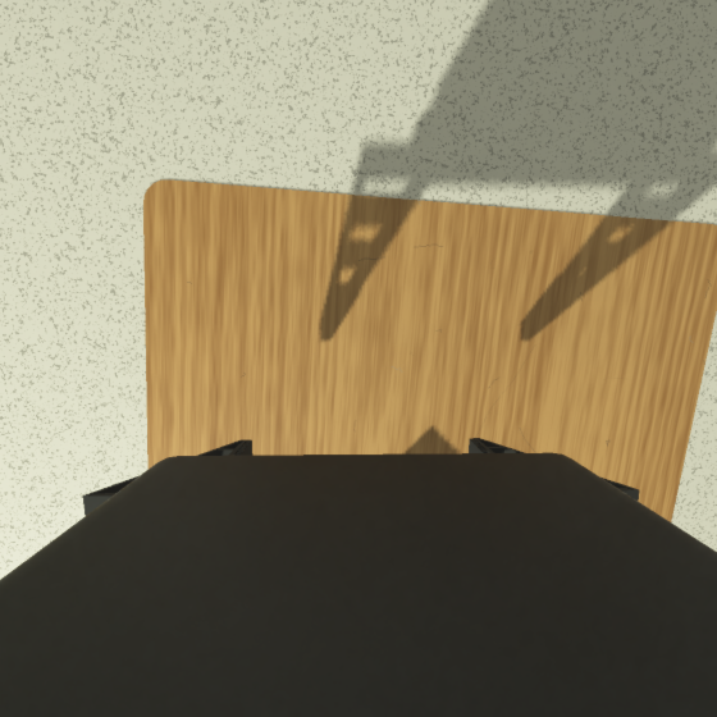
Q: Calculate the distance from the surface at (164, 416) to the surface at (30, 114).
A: 15.8 centimetres
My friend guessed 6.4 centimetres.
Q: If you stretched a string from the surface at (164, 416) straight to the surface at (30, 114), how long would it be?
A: 15.8 centimetres
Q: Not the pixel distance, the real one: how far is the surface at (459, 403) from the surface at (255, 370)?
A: 11.2 centimetres
